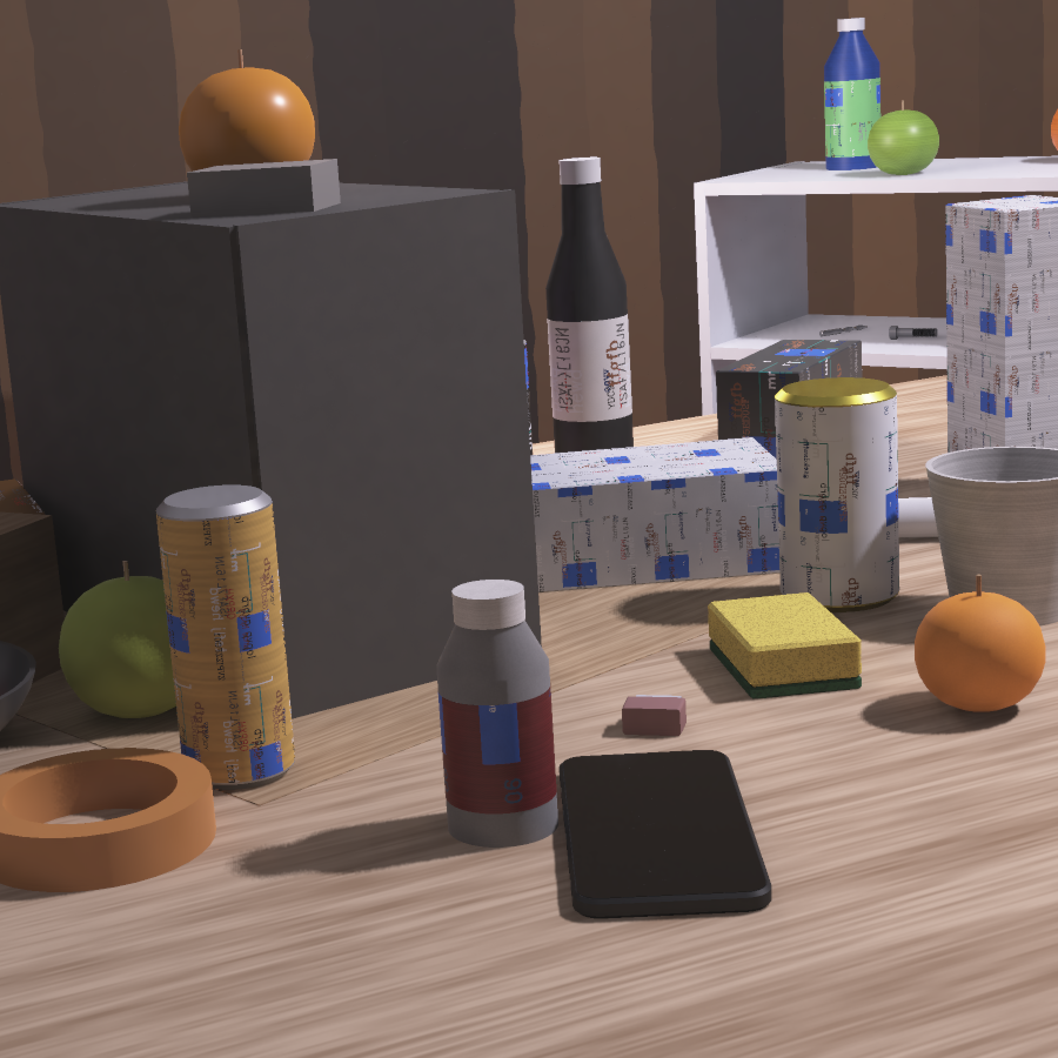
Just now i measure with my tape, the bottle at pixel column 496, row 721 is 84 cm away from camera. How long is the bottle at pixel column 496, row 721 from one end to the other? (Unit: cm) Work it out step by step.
Depth = 84.0 cm (given)
Endpoints: (487, 579), (504, 847)
Span in the image = sqrt((504 - 487)**2 + (847 - 579)**2) = 269 px
Focal length ~ 2010 px
Actual span = depth * span in the image / focal length = 84.0 * 269 / 2010 = 11.2 cm
